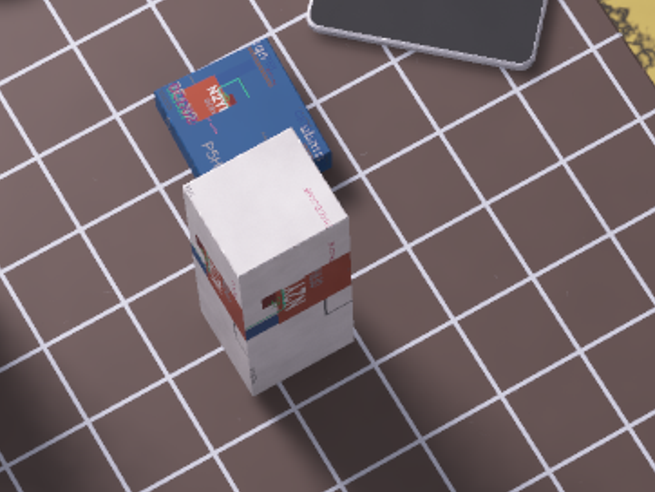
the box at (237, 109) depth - 229 cm
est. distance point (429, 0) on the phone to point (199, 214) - 32 cm
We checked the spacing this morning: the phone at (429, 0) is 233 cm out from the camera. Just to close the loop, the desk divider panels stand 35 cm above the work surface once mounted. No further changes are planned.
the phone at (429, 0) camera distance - 233 cm
